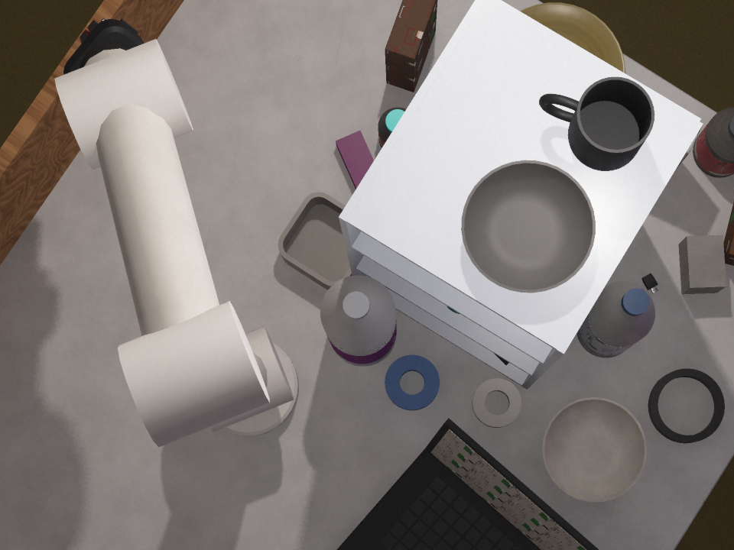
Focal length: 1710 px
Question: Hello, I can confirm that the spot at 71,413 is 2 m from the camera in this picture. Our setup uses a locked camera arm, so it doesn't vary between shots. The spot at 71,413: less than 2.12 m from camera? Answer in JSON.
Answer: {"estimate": true}

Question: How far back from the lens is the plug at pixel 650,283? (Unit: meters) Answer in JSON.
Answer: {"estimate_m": 2}

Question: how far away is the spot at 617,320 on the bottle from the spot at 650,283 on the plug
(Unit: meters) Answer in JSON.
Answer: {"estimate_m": 0.22}

